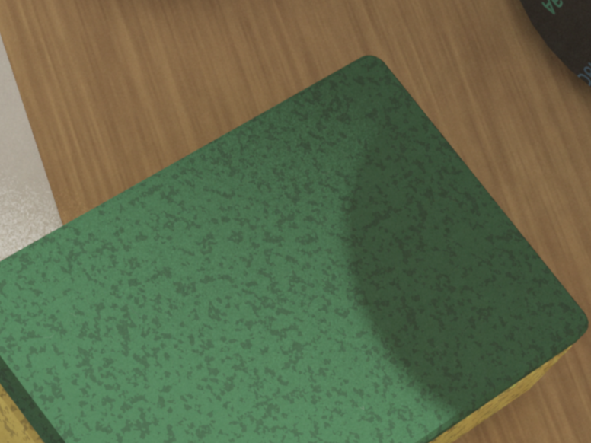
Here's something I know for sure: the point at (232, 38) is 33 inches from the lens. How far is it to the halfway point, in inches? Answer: 16.5
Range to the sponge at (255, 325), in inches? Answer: 29.3
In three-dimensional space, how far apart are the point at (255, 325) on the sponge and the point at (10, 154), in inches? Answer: 3.8
